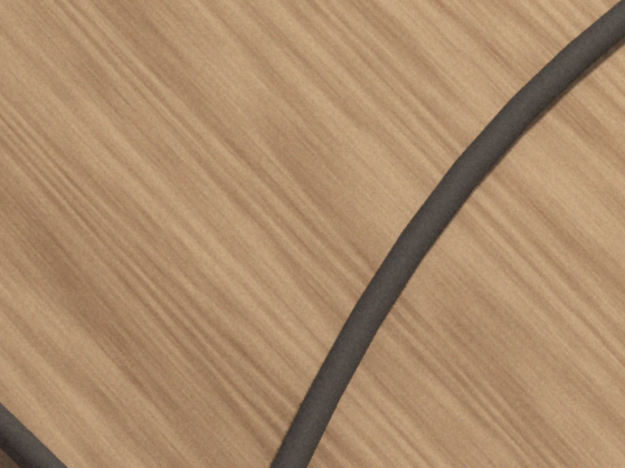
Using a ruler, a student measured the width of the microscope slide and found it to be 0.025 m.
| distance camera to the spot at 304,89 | 0.59 m |
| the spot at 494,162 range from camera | 0.58 m |
